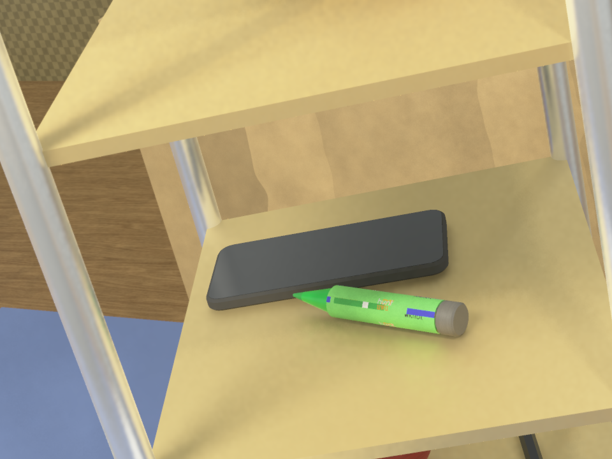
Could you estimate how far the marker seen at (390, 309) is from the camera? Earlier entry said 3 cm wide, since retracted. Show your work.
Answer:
Real size ≈ 1.8 cm
Endpoints: (378, 324), (382, 291)
Size in pixels = √((382 − 378)² + (324 − 291)²) = 33 px
Focal length ≈ 1270 px
Distance from the camera = focal length × real size / size in pixels = 1270 × 1.8 / 33 = 69.3 cm
